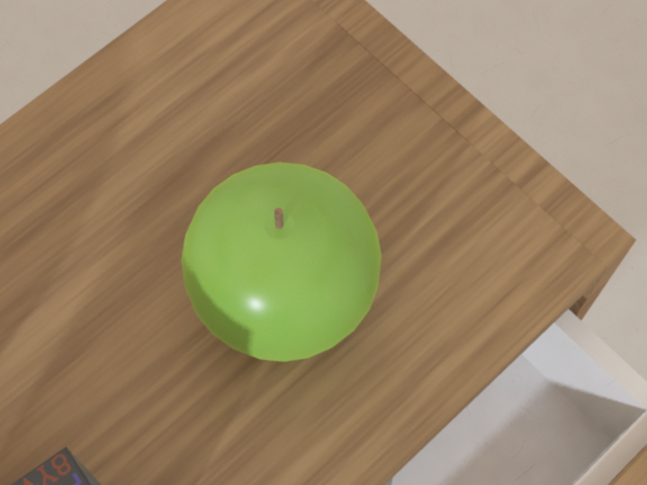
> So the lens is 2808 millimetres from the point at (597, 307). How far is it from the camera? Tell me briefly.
That's 2808 millimetres.
